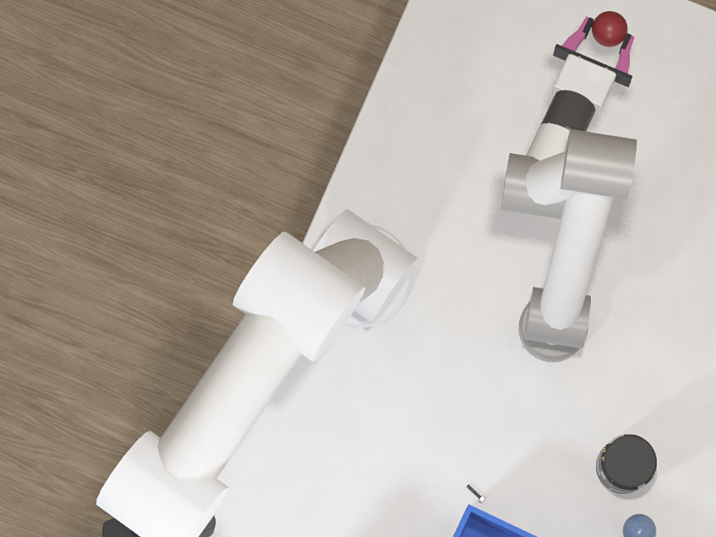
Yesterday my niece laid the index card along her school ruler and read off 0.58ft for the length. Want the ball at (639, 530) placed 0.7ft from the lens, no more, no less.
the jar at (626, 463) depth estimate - 9.2ft
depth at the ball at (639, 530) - 9.3ft
